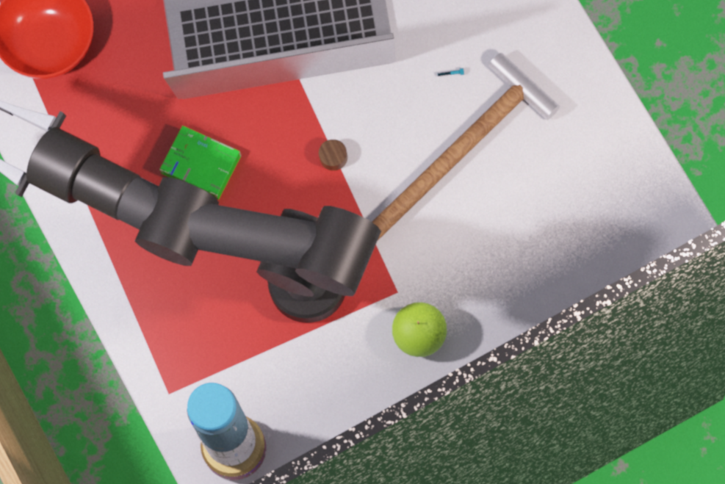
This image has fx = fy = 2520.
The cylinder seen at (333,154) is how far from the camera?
Maybe 3.42 m.
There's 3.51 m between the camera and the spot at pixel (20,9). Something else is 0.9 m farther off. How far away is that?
It works out to 4.41 m.
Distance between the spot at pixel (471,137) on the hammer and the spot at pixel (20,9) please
It comes to 0.66 m.
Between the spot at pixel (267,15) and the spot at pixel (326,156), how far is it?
I get 0.23 m.
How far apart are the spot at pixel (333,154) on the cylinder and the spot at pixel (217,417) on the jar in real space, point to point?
It comes to 0.51 m.
